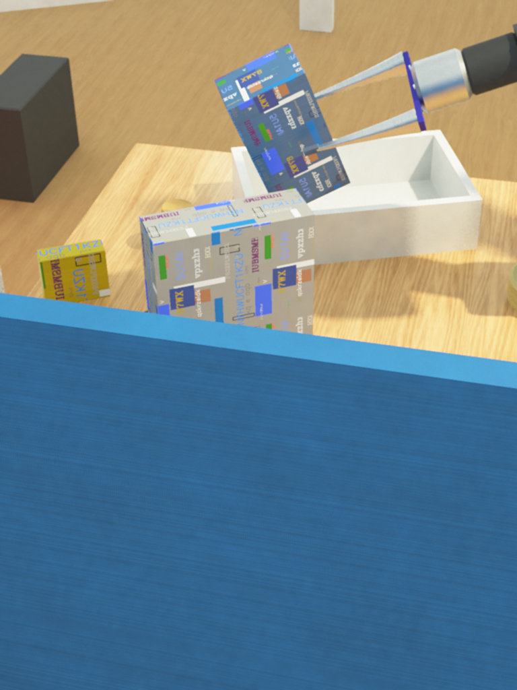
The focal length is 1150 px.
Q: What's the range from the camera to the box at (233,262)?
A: 119.4 centimetres
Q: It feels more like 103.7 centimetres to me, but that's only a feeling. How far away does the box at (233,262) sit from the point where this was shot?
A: 119.4 centimetres
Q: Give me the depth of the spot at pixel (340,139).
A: 121.8 centimetres
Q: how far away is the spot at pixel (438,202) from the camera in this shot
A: 148.3 centimetres
